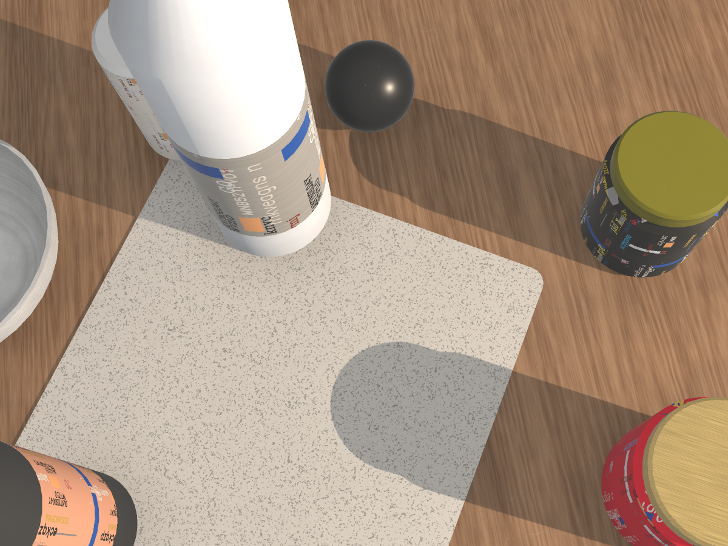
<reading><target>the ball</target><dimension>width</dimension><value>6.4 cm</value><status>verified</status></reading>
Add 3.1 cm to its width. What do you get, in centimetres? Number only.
9.5

